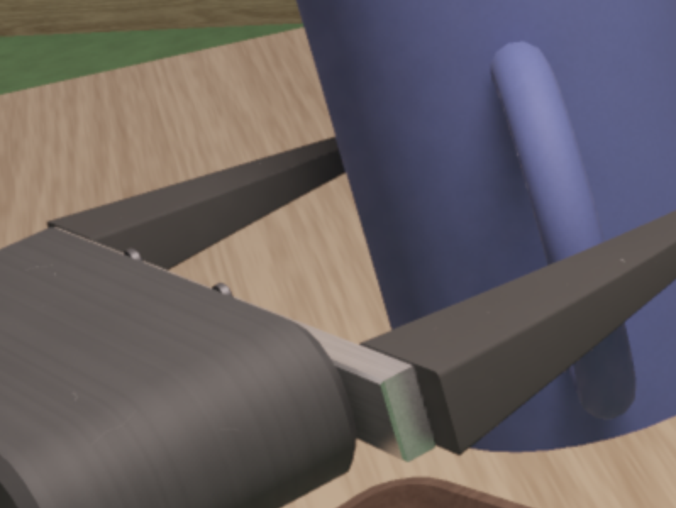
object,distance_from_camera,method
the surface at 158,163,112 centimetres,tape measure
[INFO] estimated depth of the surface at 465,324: 26.5 centimetres
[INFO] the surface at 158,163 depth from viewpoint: 112 centimetres
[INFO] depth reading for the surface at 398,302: 33.5 centimetres
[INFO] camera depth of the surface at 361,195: 33.1 centimetres
